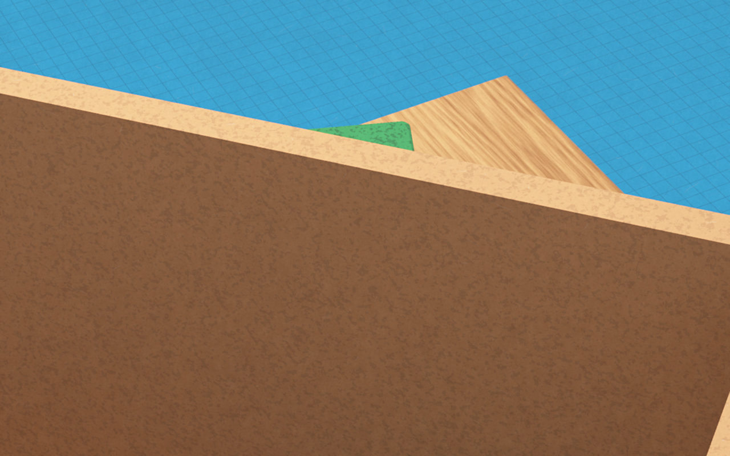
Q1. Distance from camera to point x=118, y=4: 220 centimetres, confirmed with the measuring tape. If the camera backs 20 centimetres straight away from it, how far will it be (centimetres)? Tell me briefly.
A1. That comes to 240 centimetres.

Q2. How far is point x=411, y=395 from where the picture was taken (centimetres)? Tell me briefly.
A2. That's 51 centimetres.

